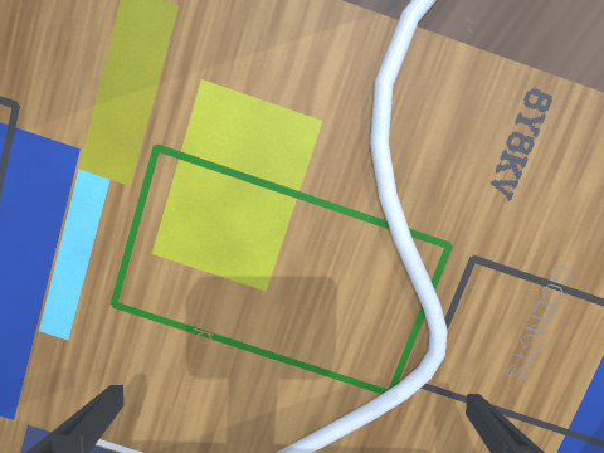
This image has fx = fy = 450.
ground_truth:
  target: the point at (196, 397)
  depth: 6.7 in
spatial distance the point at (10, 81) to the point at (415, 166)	5.5 in.
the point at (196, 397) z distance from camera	6.7 in.
